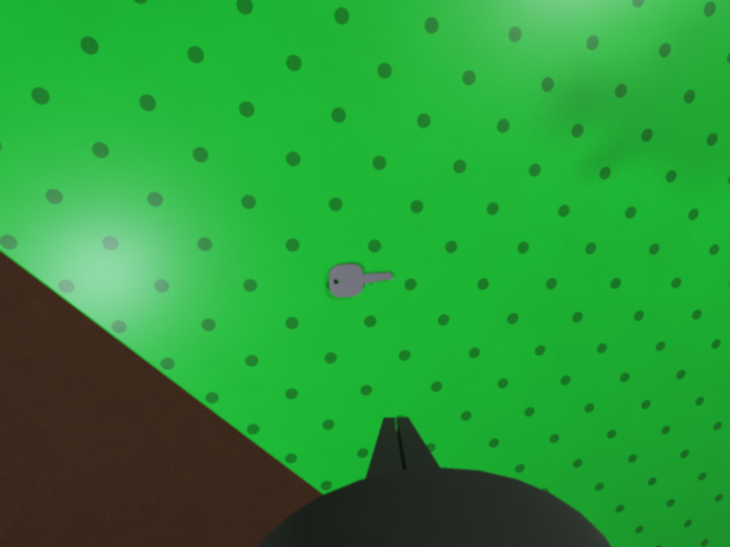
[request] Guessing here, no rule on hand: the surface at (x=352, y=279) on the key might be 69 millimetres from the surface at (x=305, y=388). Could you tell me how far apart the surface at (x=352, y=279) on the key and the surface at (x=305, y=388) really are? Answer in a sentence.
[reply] The Euclidean distance from the surface at (x=352, y=279) on the key to the surface at (x=305, y=388) measures 91 millimetres.
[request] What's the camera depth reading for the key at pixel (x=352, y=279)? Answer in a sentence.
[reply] The depth of the key at pixel (x=352, y=279) is 314 millimetres.
